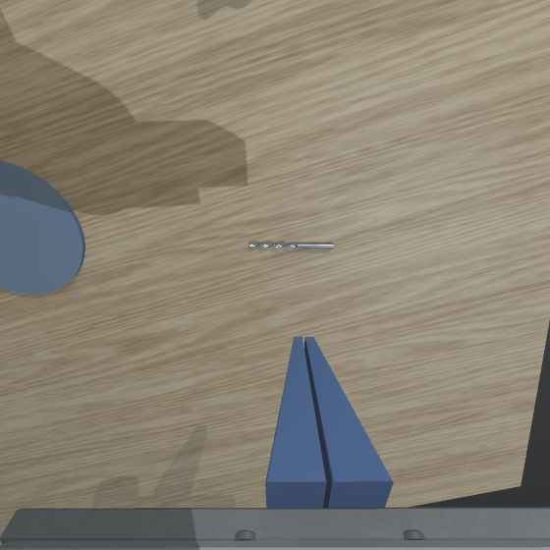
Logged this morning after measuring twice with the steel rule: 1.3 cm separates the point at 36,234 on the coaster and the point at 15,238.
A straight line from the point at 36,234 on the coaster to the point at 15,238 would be 1.3 cm long.
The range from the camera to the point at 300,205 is 17.9 cm.
